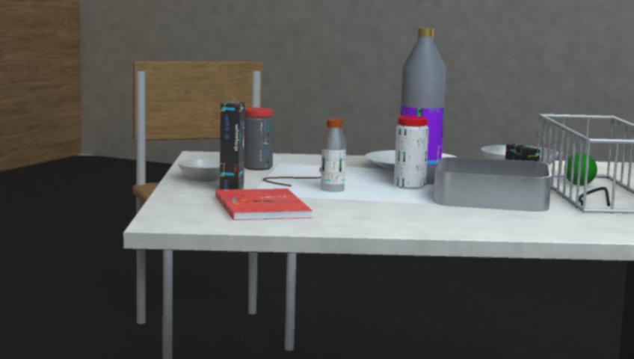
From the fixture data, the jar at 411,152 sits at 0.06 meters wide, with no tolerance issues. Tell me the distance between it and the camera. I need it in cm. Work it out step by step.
Physical size ≈ 6.0 cm (given)
Edges: (395, 151), (427, 153)
Size in the image = √((427 − 395)² + (153 − 151)²) = 32 px
Focal length ≈ 1060 px
Depth = focal length × physical size / size in the image = 1060 × 6.0 / 32 = 198.8 cm
